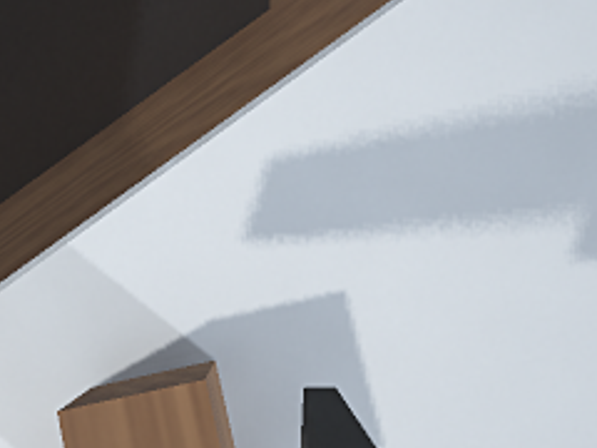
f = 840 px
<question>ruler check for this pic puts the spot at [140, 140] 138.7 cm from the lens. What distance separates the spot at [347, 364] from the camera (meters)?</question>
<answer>Roughly 0.261 m</answer>
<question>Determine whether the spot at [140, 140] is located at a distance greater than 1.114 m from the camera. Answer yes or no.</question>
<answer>Yes</answer>
